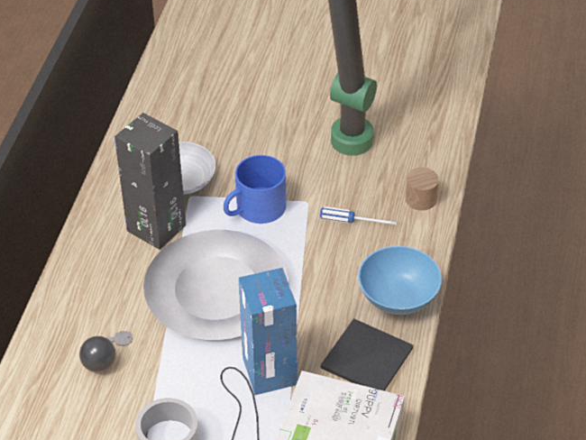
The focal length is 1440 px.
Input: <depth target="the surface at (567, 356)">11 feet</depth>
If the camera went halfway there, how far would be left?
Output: 5.5 feet.
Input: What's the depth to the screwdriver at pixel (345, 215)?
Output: 8.3 feet.
